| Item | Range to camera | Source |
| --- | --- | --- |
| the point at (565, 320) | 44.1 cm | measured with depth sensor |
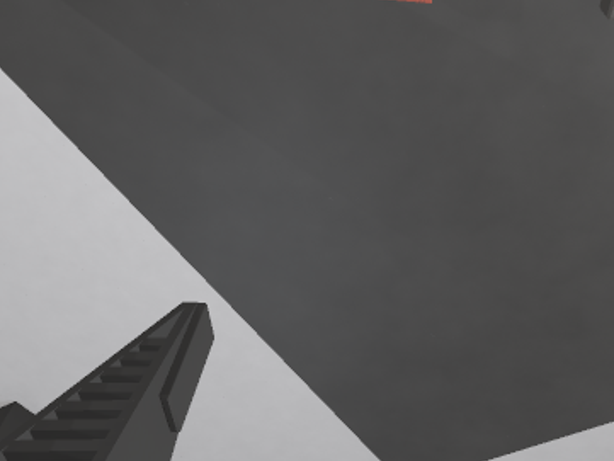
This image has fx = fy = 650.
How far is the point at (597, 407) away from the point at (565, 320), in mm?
Roughly 106 millimeters.
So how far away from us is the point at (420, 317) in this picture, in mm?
Roughly 455 millimeters.
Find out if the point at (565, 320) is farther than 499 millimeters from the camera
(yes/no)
No.
